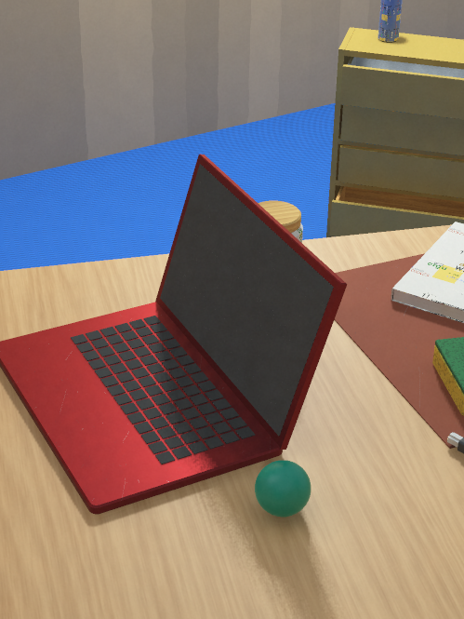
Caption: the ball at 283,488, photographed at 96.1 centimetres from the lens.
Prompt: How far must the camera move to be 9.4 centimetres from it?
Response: 86.7 centimetres

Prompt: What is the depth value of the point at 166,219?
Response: roughly 292.5 centimetres

